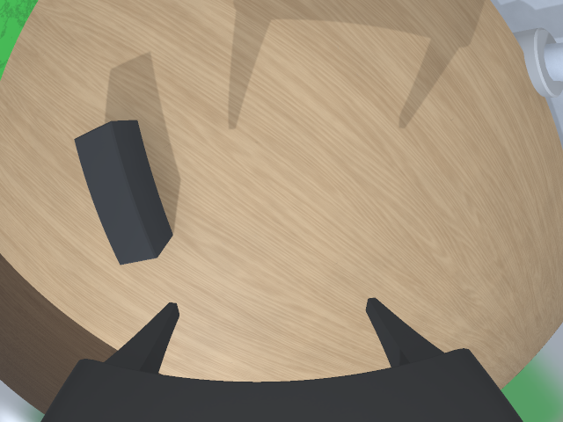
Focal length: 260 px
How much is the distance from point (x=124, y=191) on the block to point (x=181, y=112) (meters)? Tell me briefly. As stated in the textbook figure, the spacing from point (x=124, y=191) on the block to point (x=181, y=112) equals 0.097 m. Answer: I'll go with the given 0.097 m.
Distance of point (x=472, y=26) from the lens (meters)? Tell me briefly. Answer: The depth is 0.211 m.
